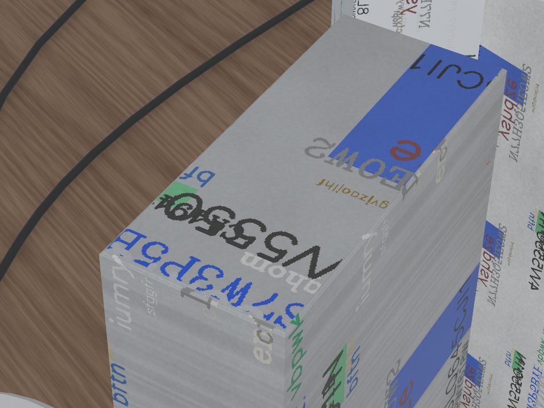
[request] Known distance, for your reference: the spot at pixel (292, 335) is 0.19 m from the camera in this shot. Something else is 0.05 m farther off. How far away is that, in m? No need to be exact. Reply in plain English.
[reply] That comes to 0.24 m.
